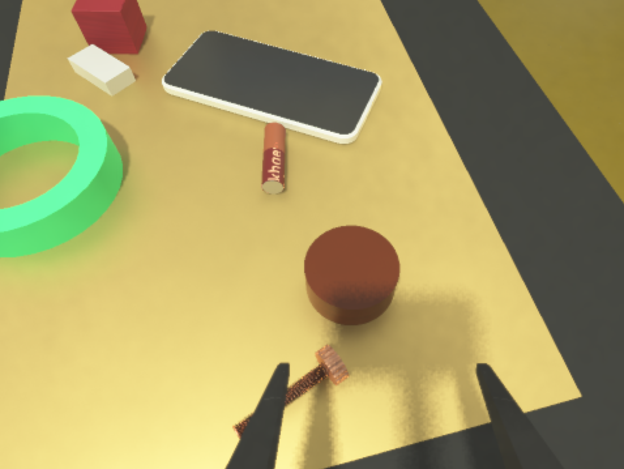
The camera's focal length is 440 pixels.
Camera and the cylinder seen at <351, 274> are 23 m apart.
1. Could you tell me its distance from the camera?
About 22.9cm, going by the photo. Is 23 m a typo?
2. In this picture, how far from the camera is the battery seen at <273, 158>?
About 28.5cm
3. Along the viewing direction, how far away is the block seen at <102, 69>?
About 33.9cm
